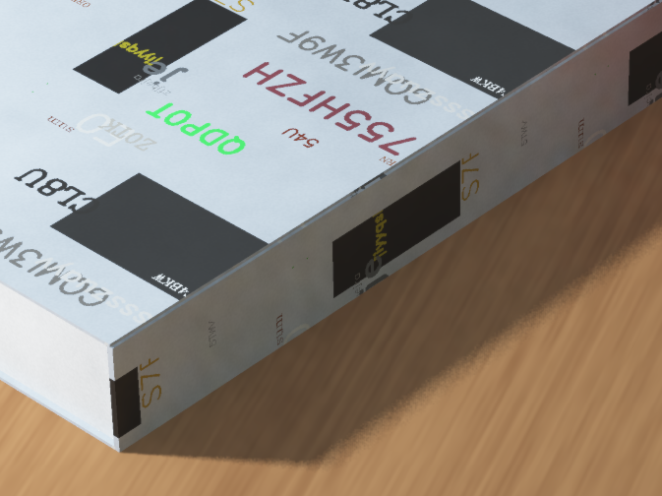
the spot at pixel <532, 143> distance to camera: 106.9 centimeters
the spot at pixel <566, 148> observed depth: 108.3 centimeters
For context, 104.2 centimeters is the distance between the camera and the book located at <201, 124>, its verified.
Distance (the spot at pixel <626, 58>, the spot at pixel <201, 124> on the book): 13.1 centimeters
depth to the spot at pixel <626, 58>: 108.8 centimeters
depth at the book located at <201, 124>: 104.2 centimeters
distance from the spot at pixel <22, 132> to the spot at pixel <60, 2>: 6.7 centimeters
